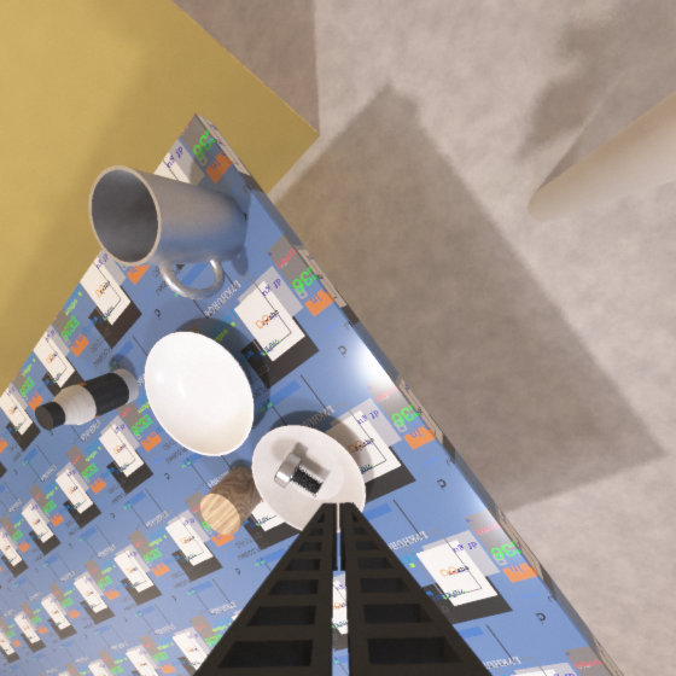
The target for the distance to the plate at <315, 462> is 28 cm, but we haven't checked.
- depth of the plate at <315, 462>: 39 cm
